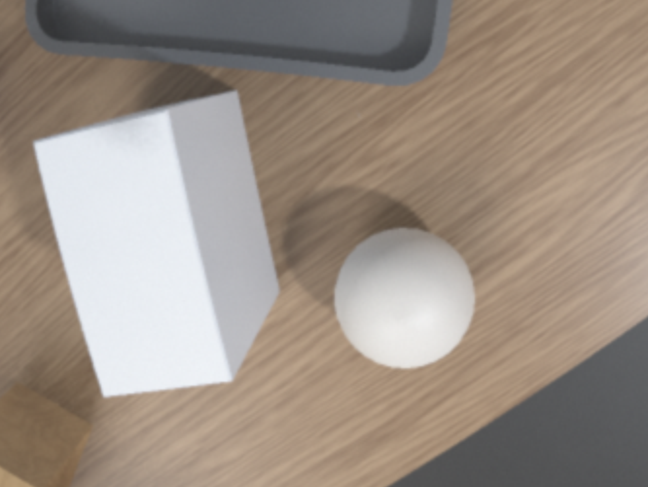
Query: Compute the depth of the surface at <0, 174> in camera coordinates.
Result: ~13 inches
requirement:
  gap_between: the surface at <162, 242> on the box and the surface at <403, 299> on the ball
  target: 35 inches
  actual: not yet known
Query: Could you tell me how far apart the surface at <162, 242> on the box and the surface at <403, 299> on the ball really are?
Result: ~3.5 inches
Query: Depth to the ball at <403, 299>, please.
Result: ~10.5 inches
